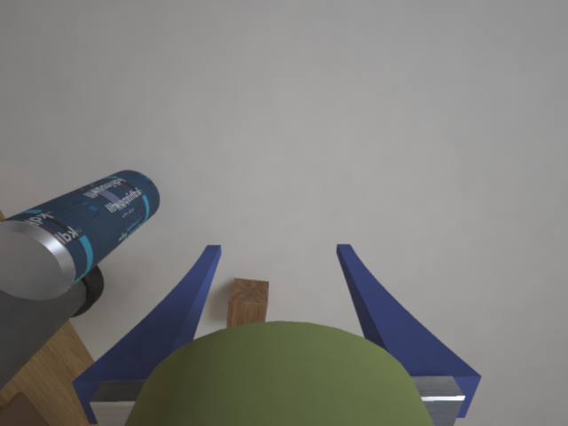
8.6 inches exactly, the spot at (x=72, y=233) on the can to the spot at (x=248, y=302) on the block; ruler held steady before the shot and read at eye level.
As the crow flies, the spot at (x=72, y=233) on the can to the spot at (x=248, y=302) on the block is 8.6 inches.
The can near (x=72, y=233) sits 8.3 inches from the camera.
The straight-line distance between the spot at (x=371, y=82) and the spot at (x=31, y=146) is 16.5 inches.
